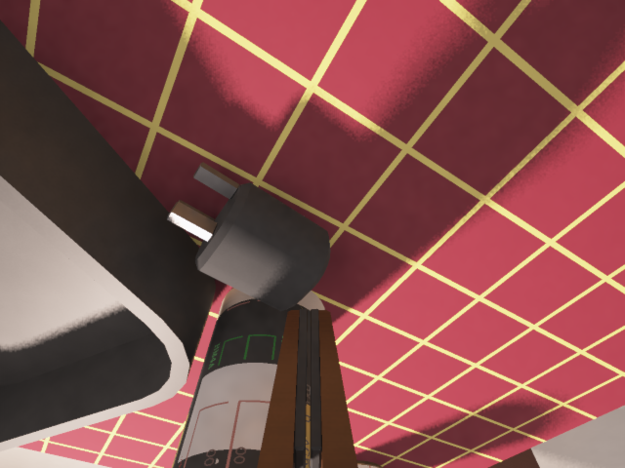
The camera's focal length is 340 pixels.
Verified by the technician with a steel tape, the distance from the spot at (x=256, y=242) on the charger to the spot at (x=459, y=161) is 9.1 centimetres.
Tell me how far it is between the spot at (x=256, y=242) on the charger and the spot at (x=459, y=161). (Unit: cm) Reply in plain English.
9.1 centimetres, as you mentioned.
